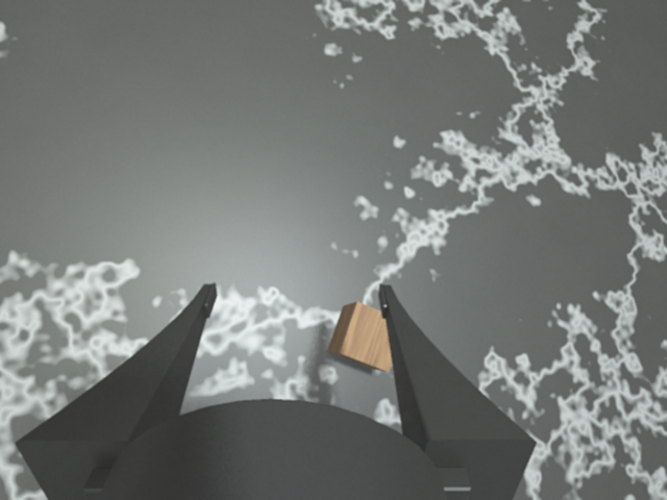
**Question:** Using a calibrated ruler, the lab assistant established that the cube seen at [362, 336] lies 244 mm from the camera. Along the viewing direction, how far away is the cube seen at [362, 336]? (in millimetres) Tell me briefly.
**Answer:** The depth is 244 mm.

